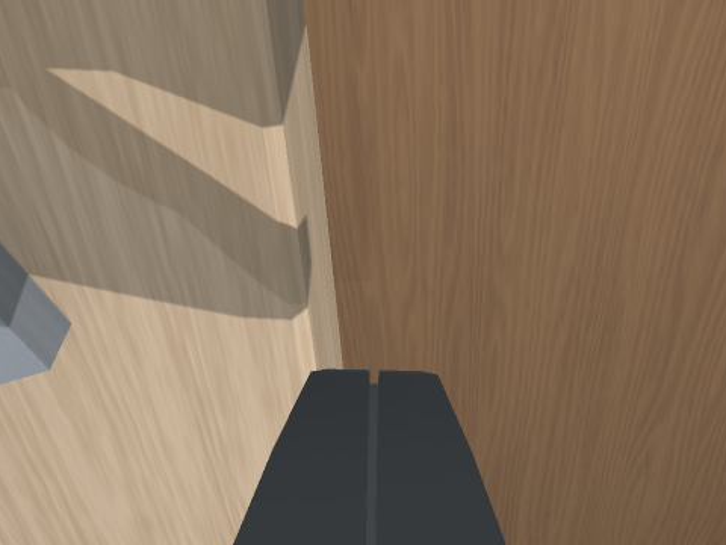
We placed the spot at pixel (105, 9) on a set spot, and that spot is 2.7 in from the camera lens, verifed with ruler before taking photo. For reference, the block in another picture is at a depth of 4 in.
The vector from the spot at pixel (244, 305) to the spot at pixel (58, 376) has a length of 1.1 in.
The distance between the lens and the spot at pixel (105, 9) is 2.7 in.
